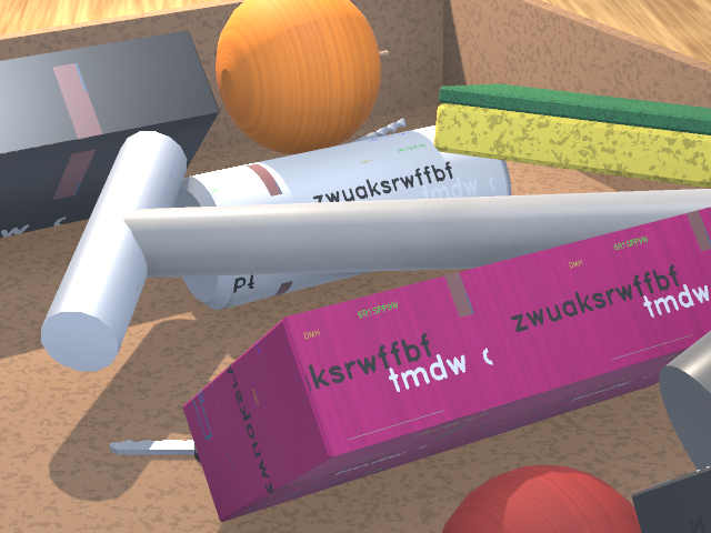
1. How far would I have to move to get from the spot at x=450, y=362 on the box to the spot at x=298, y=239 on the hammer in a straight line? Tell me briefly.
Approximately 139 millimeters.
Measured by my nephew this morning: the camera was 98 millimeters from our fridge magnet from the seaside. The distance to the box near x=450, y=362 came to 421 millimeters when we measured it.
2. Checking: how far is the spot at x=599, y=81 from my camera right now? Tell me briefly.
It's 720 millimeters away.
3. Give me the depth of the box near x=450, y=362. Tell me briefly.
You said it's 421 millimeters.
